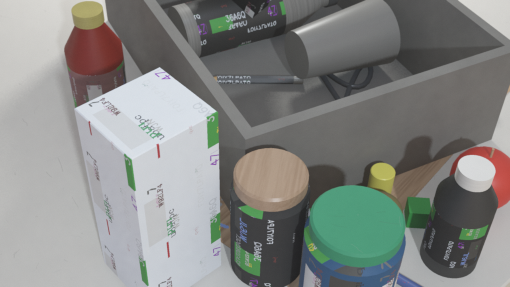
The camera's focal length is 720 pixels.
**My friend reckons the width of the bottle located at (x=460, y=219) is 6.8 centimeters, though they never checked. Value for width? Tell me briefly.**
The width of the bottle located at (x=460, y=219) is 5 centimeters.

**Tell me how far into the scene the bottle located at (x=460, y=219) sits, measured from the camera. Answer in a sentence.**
The camera depth at the bottle located at (x=460, y=219) is 59.2 centimeters.

